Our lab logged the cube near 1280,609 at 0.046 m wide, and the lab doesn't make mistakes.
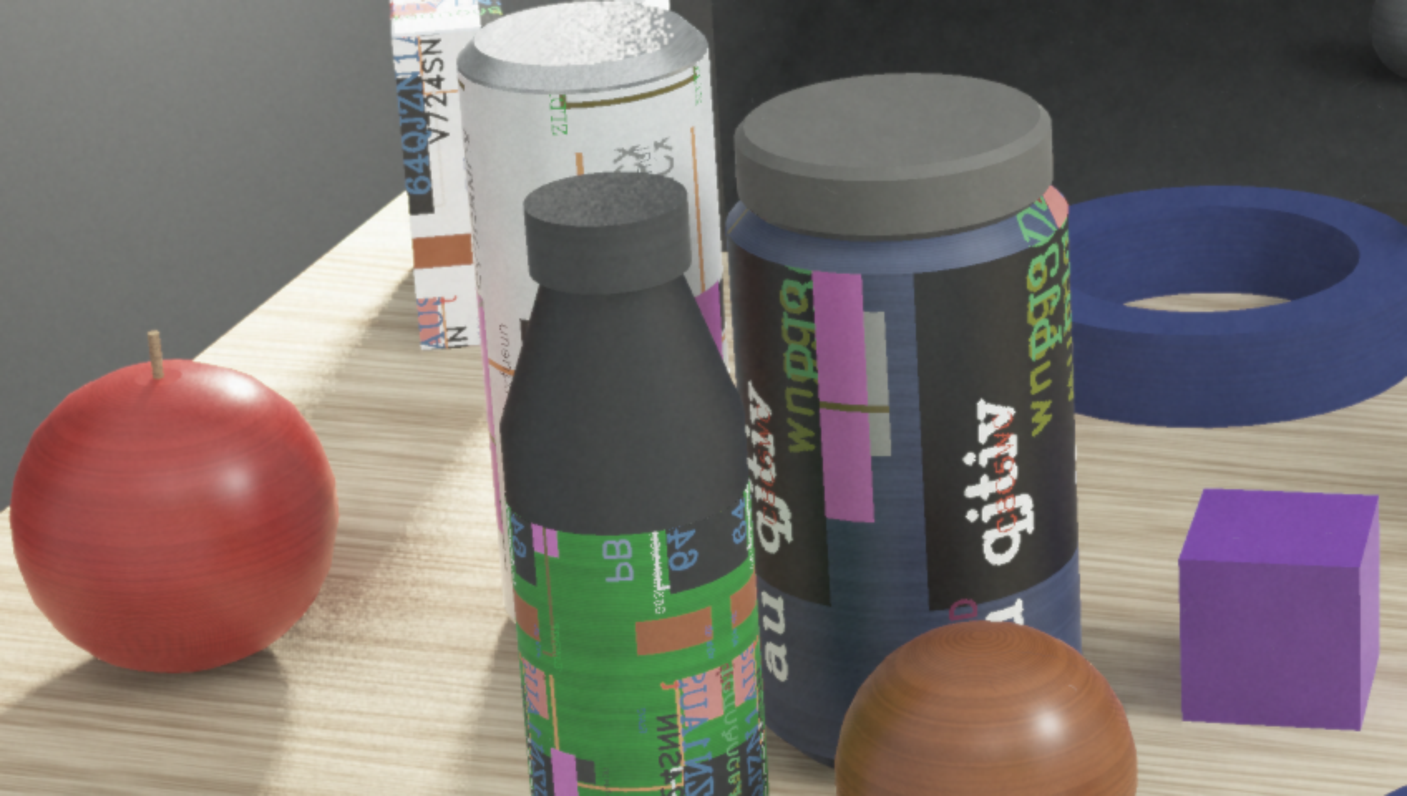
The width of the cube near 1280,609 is 0.046 m.
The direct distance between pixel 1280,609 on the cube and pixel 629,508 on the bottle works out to 0.176 m.
